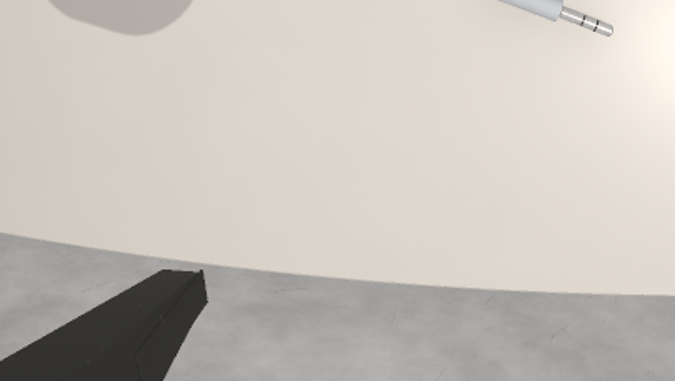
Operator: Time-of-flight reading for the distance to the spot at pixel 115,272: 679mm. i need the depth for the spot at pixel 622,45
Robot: ~402mm
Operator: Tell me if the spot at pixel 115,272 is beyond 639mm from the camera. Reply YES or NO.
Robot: YES
